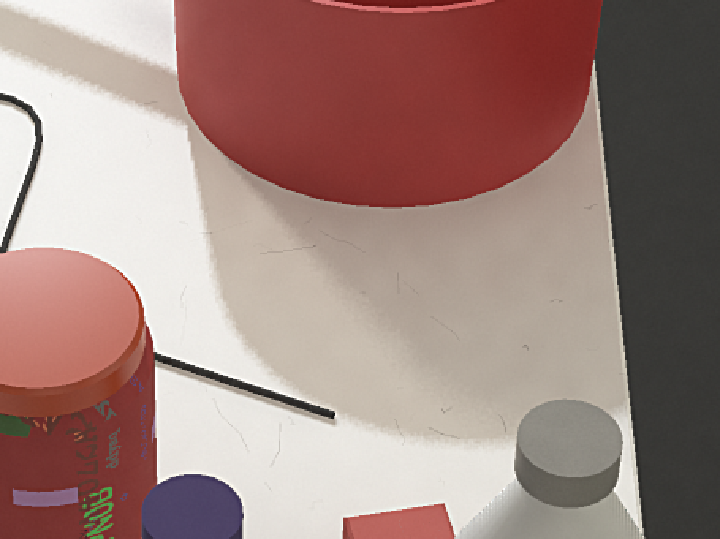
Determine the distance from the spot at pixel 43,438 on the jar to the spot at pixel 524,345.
Approximately 28.1 centimetres.
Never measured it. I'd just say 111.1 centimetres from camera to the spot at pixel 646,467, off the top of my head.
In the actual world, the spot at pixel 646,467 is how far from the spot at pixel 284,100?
Approximately 109.3 centimetres.
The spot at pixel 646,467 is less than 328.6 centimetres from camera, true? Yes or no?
Yes.
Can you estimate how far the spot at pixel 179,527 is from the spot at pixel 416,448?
Approximately 36.4 centimetres.
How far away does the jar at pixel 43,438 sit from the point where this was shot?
Approximately 106 centimetres.
